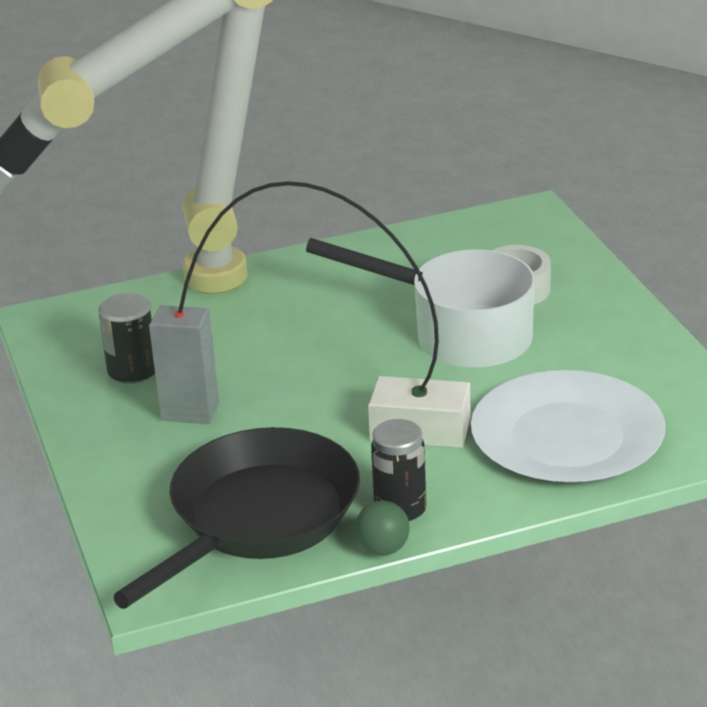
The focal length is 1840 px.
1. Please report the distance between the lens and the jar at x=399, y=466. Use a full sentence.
The jar at x=399, y=466 is at a depth of 225 cm.
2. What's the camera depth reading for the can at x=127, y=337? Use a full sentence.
The range from the camera to the can at x=127, y=337 is 256 cm.
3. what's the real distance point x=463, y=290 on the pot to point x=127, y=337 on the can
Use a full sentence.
Going straight from point x=463, y=290 on the pot to point x=127, y=337 on the can covers 51 cm.
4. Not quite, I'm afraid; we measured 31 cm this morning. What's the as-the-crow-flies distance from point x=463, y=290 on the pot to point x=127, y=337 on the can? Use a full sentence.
In the real scene, point x=463, y=290 on the pot and point x=127, y=337 on the can are separated by 31 cm, point to point.
